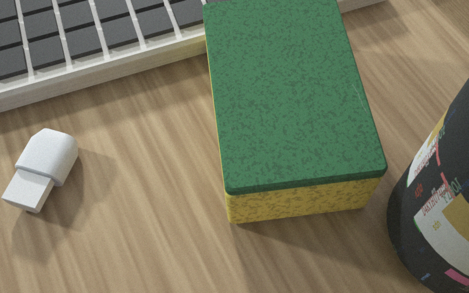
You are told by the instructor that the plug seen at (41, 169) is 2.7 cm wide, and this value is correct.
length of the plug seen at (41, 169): 4.6 cm
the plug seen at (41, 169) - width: 2.7 cm
